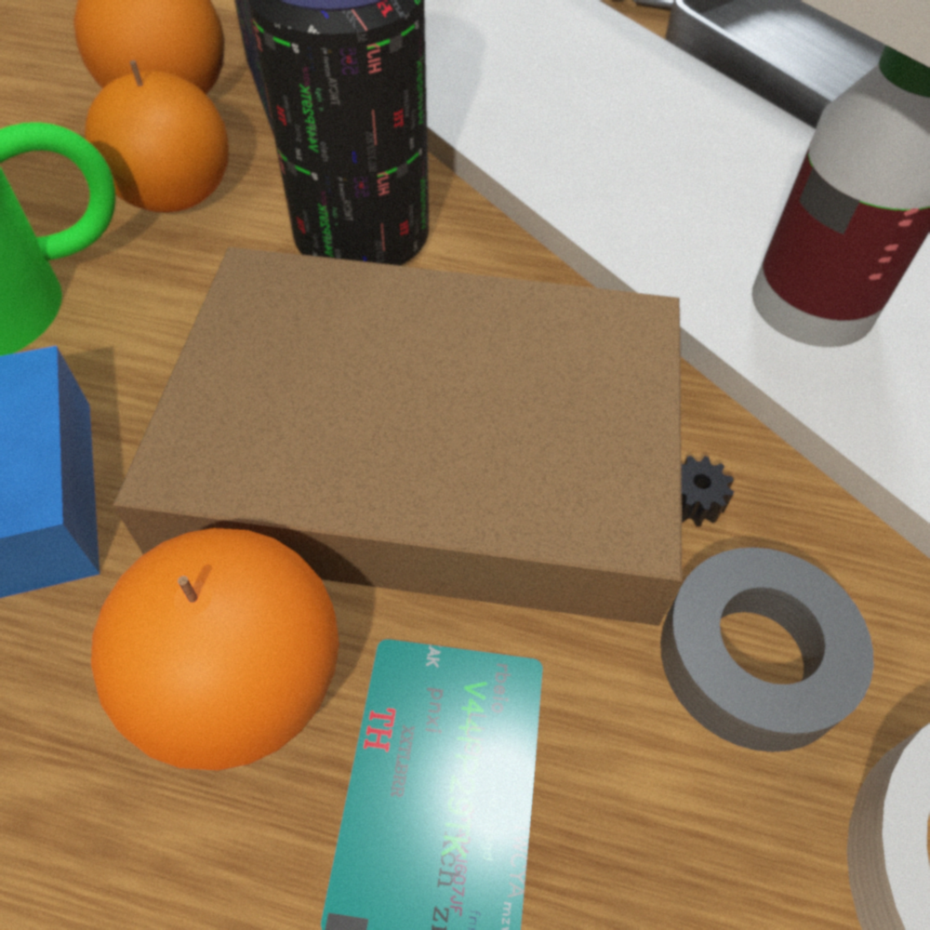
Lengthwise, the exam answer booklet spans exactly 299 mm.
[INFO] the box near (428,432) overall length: 176 mm
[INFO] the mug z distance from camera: 332 mm
